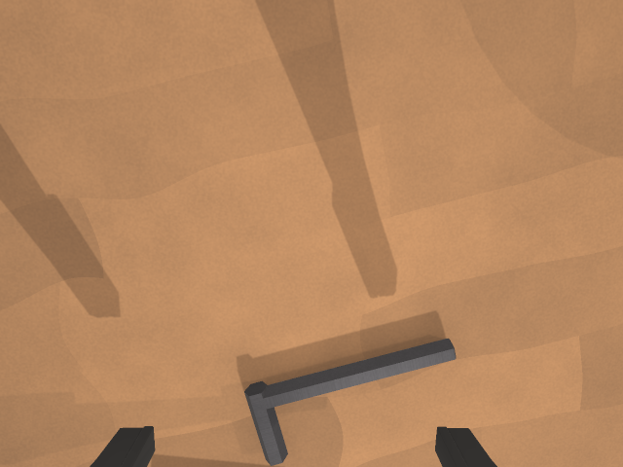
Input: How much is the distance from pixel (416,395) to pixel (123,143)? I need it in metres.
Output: 0.11 metres
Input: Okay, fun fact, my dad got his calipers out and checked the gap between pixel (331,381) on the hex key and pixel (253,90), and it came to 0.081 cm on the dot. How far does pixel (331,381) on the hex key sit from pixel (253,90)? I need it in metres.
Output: 0.081 cm can't be right. It looks like about 0.081 metres.
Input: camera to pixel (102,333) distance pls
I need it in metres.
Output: 0.111 metres
